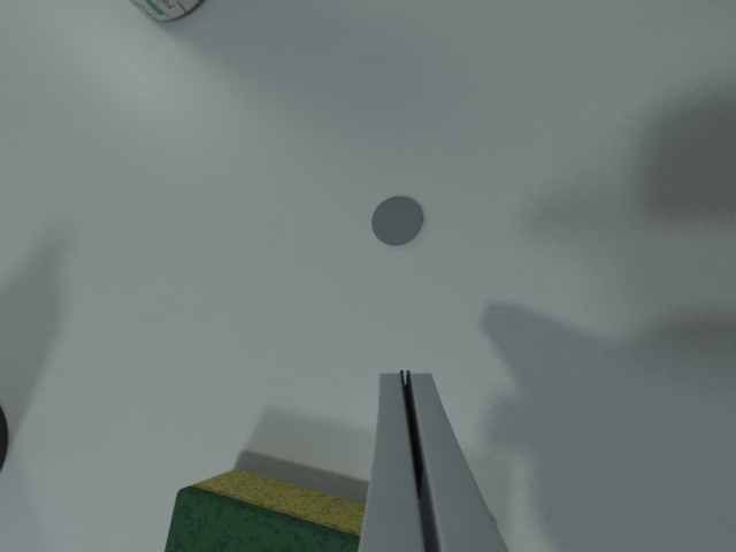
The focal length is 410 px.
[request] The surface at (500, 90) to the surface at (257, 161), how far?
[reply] approx. 0.138 m
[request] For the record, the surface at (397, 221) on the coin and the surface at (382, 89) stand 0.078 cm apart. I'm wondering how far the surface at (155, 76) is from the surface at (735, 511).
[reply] approx. 0.376 m
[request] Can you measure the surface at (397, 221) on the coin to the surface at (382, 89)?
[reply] 0.078 cm can't be right. It looks like about 0.078 m.
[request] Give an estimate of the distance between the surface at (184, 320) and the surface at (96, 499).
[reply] approx. 0.106 m
